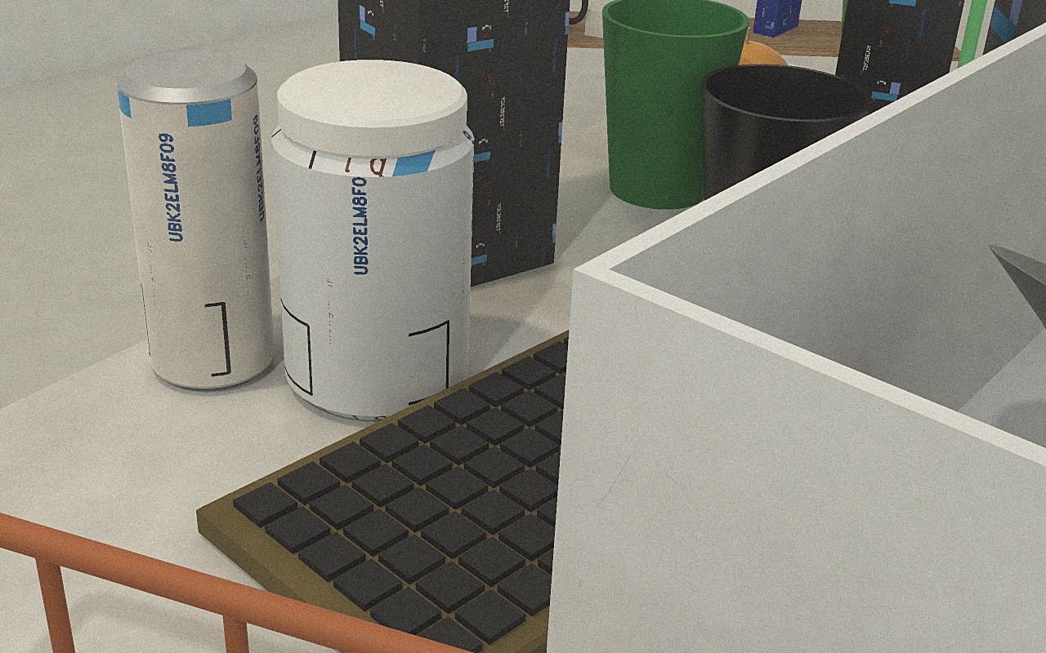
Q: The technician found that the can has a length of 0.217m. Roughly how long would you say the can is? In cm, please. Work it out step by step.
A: Physical span = 21.7 cm (from the question)
No estimate is needed, so the answer is 21.7 cm.
